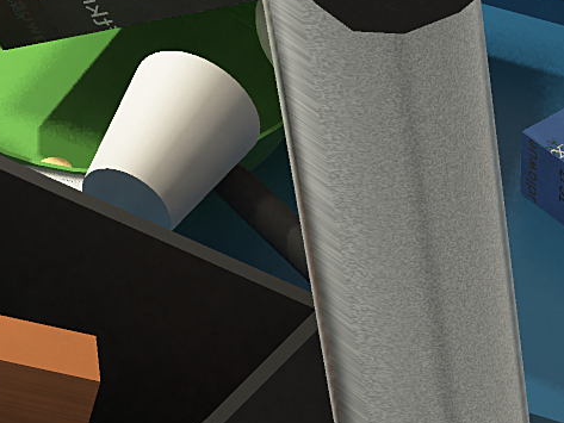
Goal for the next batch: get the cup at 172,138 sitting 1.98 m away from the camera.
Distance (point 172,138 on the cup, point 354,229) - 0.59 m
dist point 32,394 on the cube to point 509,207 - 0.44 m
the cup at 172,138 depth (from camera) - 2 m
